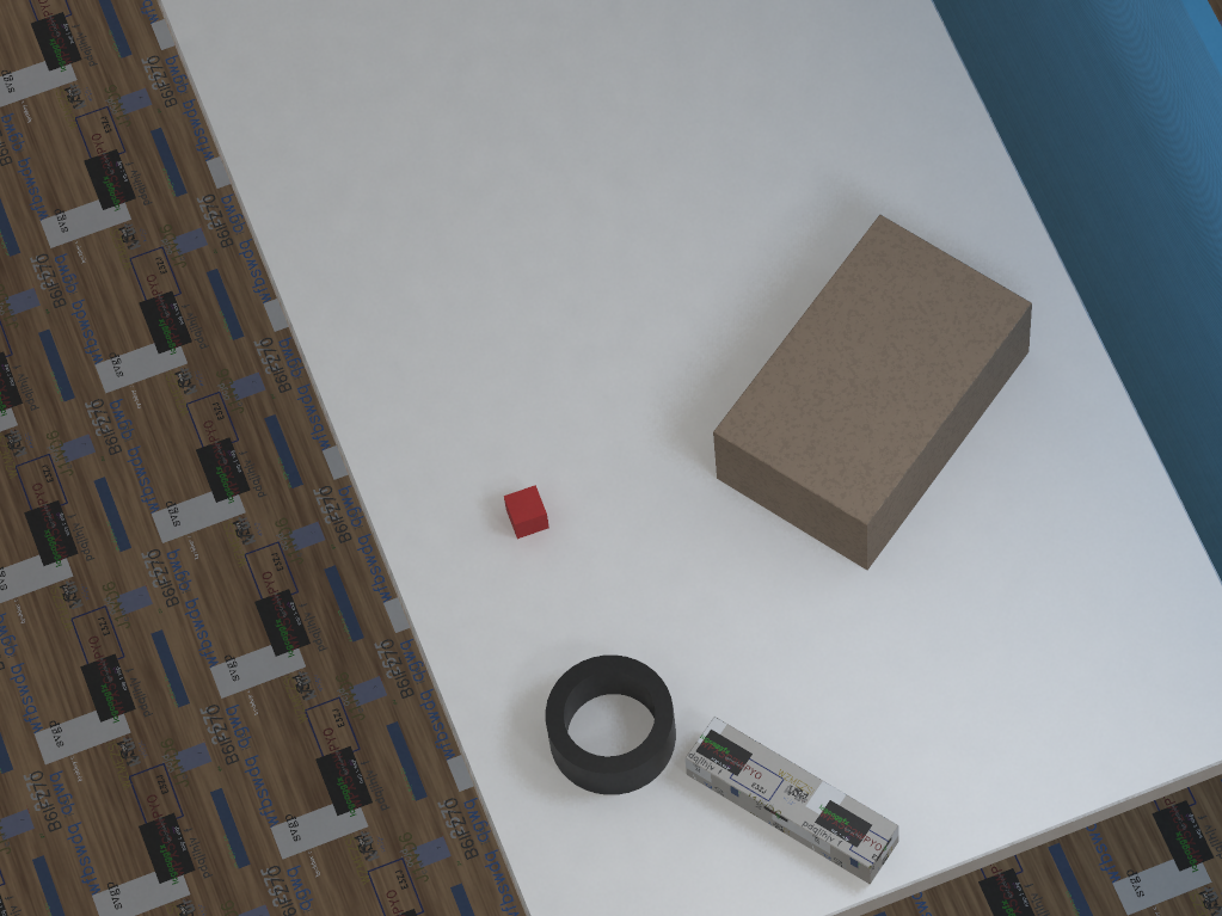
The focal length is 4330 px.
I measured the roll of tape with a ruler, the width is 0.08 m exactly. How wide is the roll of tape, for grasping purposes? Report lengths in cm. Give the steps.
Actual span ≈ 8.0 cm (given)
So the width is 8.0 cm.
